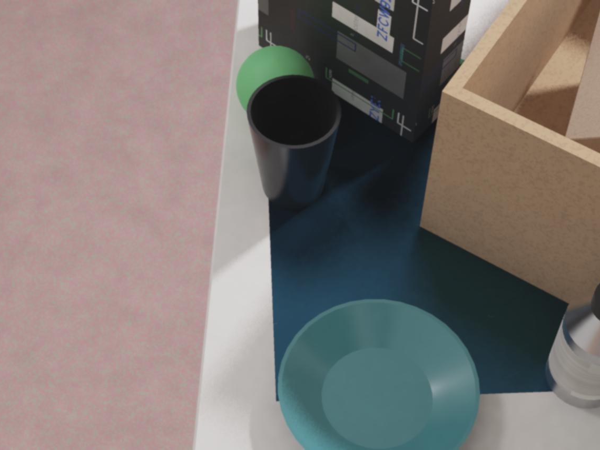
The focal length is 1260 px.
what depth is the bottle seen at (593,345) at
Around 86.8 cm
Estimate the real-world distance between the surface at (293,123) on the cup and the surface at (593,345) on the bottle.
Around 30.8 cm
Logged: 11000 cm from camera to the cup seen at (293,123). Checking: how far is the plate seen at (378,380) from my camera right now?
Around 94.1 cm
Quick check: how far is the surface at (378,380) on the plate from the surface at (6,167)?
Around 141.8 cm
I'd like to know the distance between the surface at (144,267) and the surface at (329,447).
Around 124.2 cm
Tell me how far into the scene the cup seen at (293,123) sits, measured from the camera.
That 11000 cm doesn't fit this picture. I'd estimate 102.3 cm.
